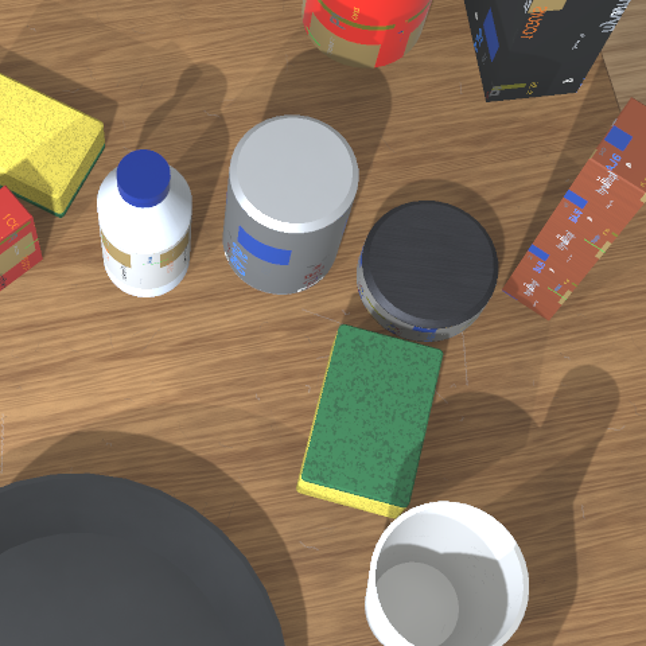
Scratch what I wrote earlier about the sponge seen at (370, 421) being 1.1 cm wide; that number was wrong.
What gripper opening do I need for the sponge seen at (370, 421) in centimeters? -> 6.5 cm
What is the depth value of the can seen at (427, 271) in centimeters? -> 85 cm
